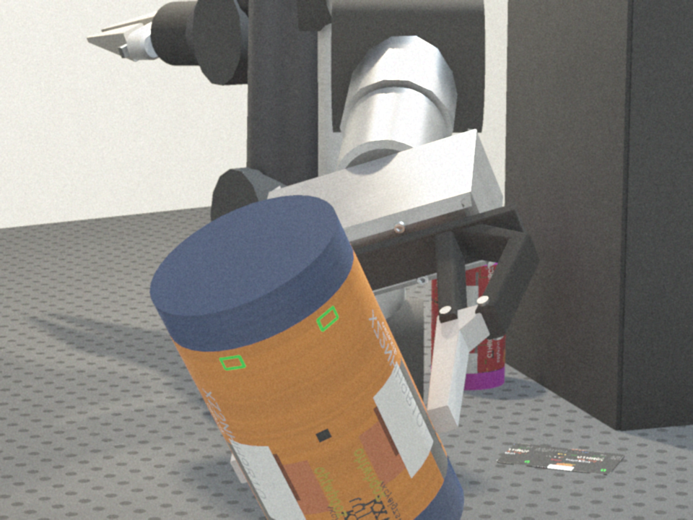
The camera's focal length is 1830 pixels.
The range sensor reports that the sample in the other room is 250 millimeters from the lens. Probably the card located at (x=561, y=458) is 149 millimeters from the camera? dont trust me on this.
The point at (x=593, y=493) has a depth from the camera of 1292 millimeters.
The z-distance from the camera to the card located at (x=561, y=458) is 1371 millimeters.
